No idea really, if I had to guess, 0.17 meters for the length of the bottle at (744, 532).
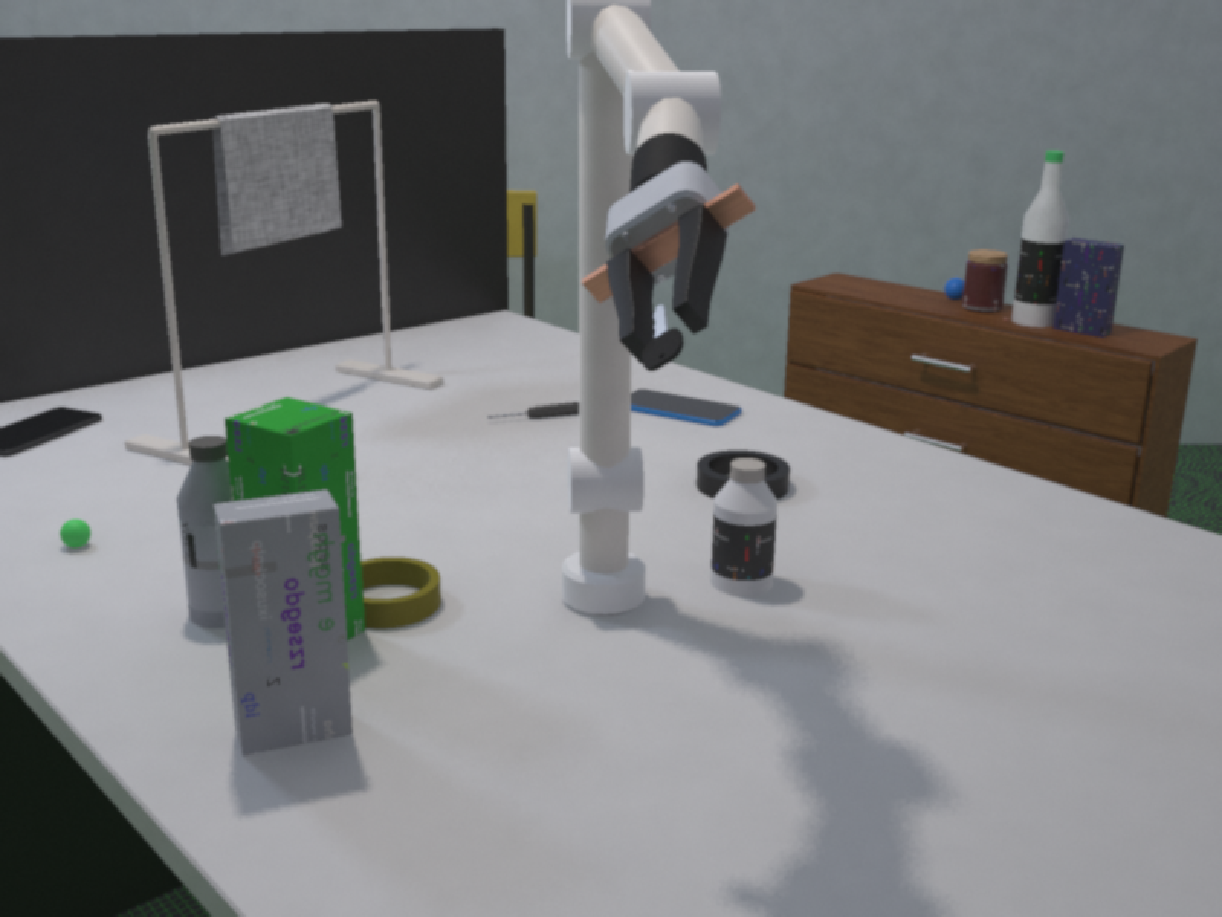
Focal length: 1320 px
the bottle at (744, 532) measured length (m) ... 0.12
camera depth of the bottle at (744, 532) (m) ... 1.16
